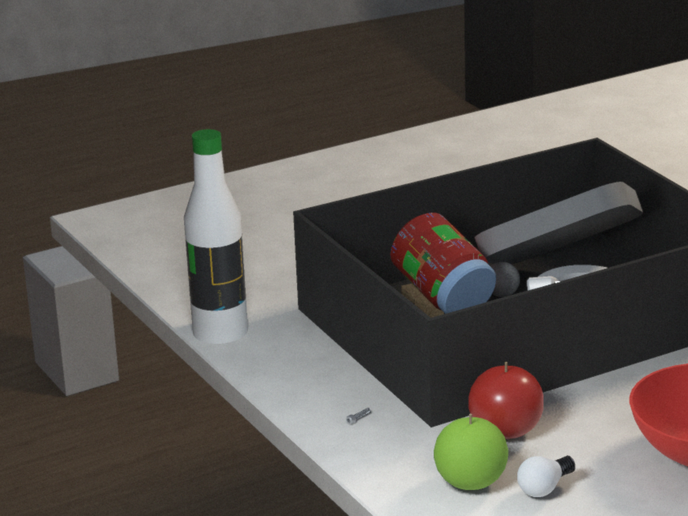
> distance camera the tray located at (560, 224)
2.08 m
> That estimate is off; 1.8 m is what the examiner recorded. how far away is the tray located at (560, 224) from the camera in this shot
1.8 m
